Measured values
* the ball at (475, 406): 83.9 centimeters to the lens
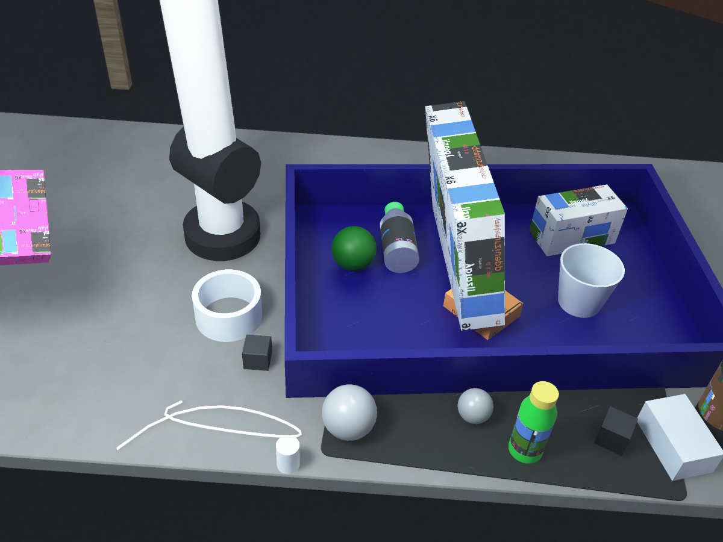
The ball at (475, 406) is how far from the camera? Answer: 83.9 centimeters
